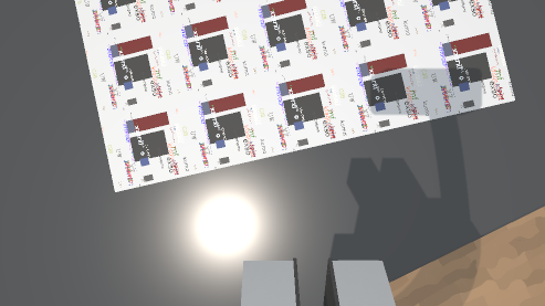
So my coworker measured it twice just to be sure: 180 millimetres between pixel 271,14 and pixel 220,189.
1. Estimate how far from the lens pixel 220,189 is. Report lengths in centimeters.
41.8
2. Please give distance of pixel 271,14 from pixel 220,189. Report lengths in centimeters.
18
